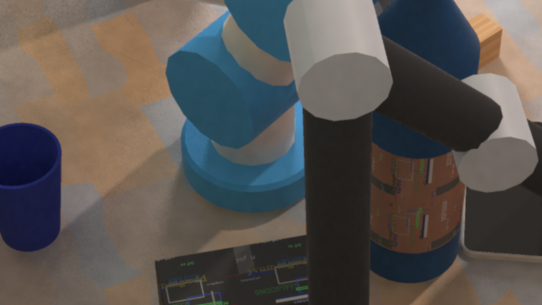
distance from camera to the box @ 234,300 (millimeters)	1249
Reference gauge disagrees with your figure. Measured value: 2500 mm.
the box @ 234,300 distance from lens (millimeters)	2500
